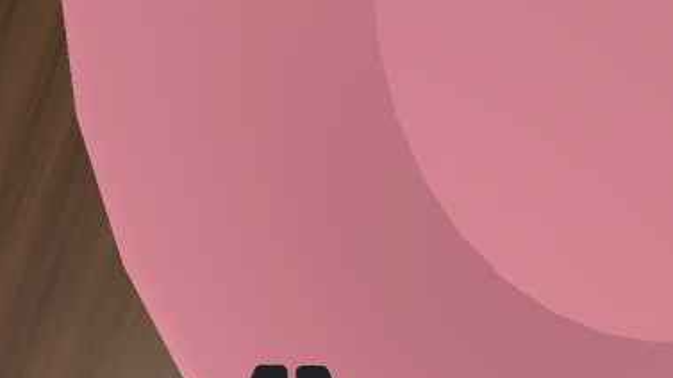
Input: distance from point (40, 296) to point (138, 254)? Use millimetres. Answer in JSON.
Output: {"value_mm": 26}
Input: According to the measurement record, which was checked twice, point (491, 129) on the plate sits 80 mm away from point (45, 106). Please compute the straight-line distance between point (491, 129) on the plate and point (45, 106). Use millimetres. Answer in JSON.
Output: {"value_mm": 80}
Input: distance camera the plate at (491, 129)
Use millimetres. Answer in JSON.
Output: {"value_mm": 187}
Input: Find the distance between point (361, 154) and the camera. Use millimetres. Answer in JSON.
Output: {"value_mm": 174}
